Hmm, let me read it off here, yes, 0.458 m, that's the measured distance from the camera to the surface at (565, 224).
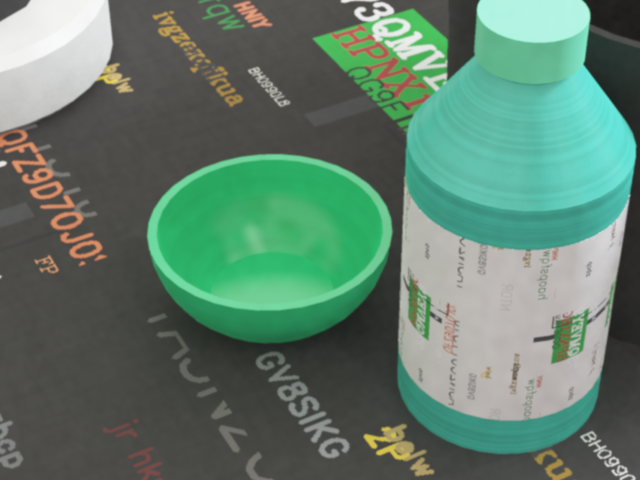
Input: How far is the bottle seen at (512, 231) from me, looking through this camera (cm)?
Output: 45.8 centimeters
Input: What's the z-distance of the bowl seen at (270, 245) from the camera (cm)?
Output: 59.7 centimeters
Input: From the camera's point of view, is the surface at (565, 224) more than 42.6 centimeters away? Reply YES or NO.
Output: YES
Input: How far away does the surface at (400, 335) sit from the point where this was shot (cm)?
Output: 53 centimeters
